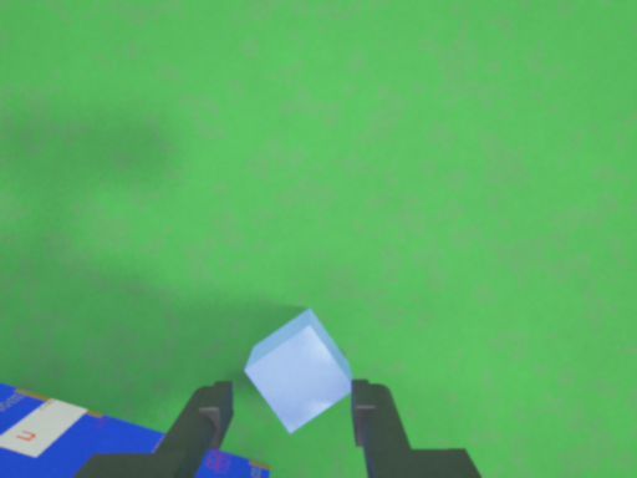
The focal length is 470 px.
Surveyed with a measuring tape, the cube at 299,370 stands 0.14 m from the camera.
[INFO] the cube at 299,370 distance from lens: 0.14 m
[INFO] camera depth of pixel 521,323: 0.164 m
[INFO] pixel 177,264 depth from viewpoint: 0.161 m
